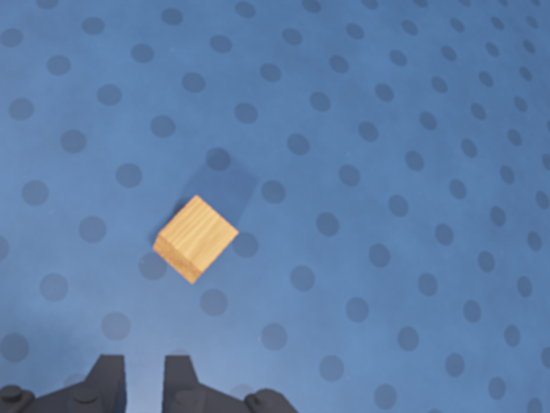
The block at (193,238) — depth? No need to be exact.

36cm.

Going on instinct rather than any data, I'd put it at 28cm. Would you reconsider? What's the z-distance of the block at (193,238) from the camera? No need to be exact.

36cm.

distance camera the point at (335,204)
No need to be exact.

44cm.

